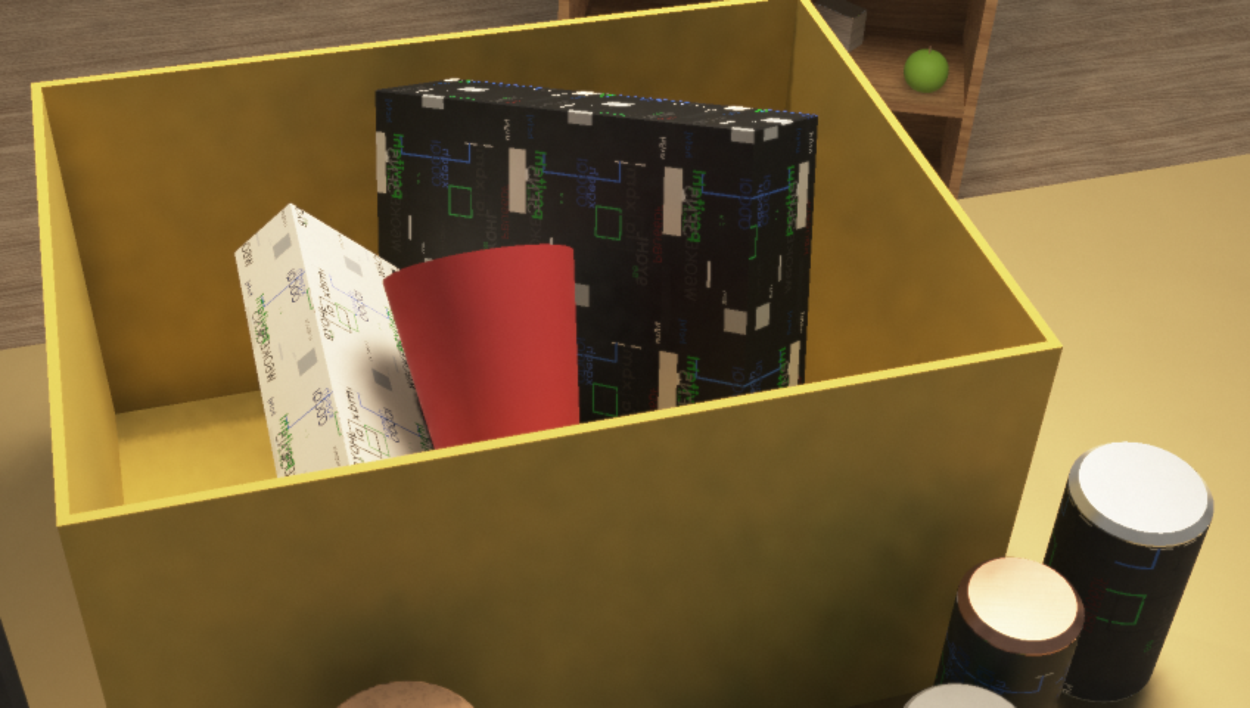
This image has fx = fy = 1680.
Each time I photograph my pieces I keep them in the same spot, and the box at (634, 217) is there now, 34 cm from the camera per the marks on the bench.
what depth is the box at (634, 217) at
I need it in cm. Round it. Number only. 34
